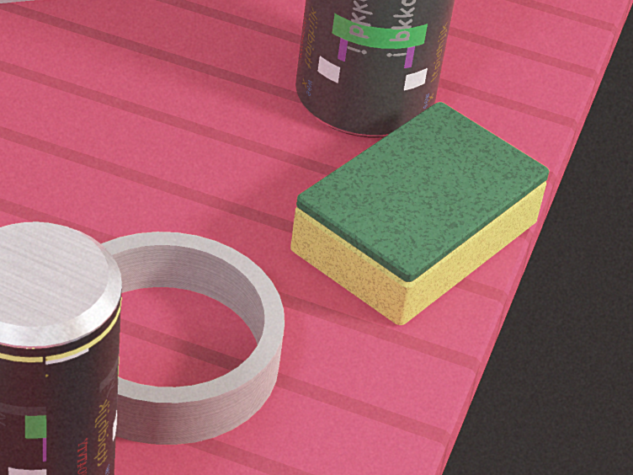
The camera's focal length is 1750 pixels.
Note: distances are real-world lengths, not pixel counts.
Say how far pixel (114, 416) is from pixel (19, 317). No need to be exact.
around 0.07m
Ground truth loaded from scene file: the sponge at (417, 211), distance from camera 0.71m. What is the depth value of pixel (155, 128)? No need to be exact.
around 0.78m
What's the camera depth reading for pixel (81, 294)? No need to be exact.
around 0.52m
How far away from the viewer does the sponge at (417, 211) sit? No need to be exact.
0.71m
